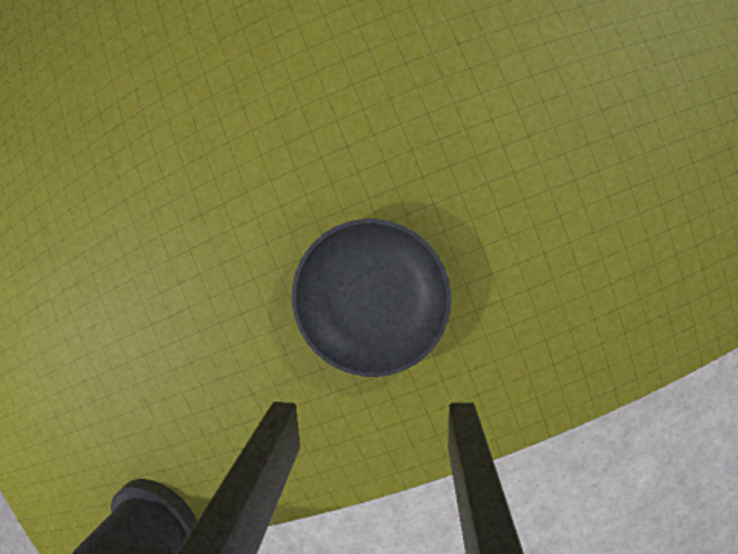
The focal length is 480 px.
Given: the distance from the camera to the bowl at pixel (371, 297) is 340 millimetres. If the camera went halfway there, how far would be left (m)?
0.17
